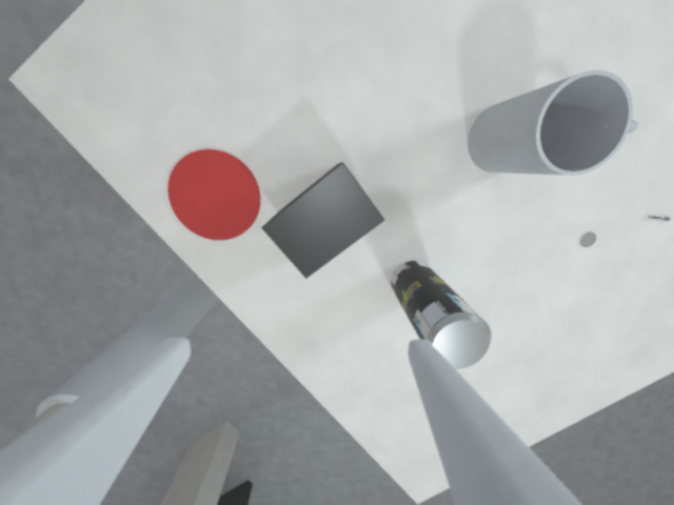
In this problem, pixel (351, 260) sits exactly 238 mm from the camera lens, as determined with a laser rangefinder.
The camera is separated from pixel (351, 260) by 238 mm.
